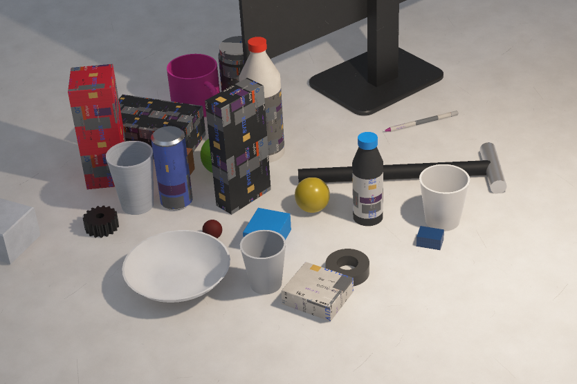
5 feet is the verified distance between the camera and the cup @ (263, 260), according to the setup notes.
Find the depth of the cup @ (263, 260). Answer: The camera is 5 feet from the cup @ (263, 260).
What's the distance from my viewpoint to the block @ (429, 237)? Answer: The camera is 5.4 feet from the block @ (429, 237).
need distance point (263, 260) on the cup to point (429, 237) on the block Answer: Straight line: 0.9 feet.
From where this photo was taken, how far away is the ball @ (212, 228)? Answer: It's 5.5 feet away.
